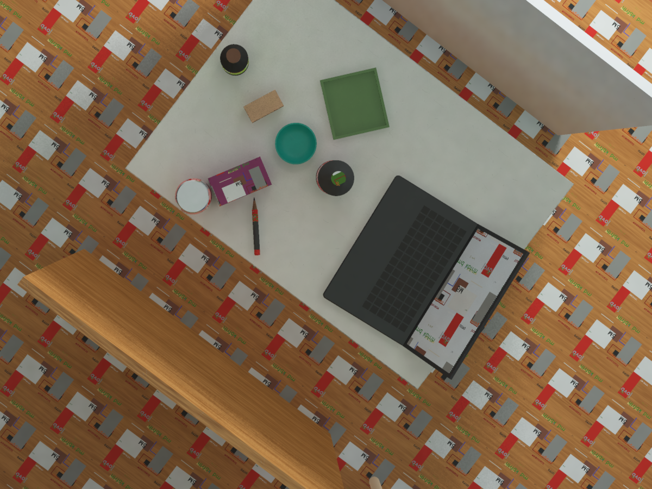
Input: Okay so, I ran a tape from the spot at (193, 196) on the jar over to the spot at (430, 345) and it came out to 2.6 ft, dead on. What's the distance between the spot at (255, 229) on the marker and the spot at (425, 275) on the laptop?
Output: 1.7 ft
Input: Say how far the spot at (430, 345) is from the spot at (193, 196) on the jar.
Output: 2.6 ft
